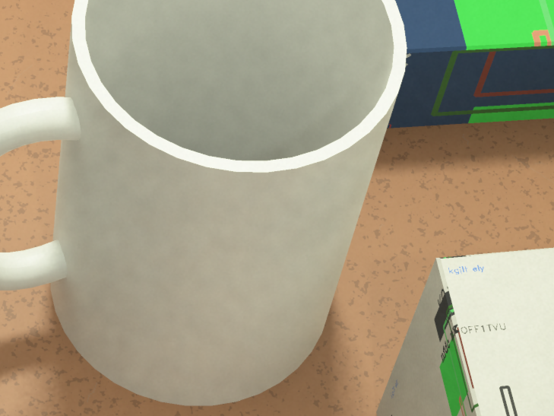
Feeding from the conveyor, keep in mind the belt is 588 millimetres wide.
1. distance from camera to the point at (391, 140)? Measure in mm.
598 millimetres.
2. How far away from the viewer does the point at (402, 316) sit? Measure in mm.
566 millimetres.
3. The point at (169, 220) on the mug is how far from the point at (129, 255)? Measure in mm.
24 millimetres.
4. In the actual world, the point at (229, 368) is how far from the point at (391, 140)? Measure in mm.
105 millimetres.
